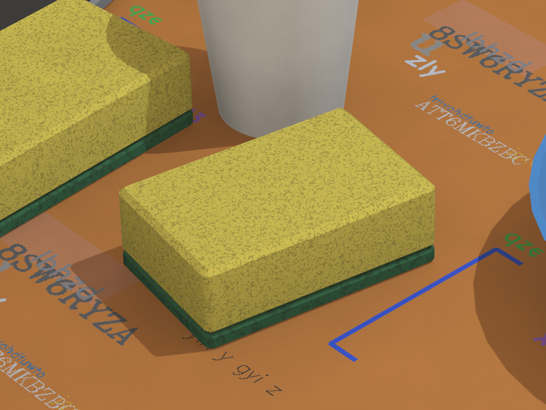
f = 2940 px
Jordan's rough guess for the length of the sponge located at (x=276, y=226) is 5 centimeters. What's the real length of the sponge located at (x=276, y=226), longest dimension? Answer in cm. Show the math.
Depth ≈ 101.8 cm
Endpoints: (138, 278), (421, 174)
Size in the image = sqrt((421 - 138)^2 + (278 - 174)^2) = 302 px
Actual size = depth * size in the image / focal length = 101.8 * 302 / 2940 = 10.5 cm
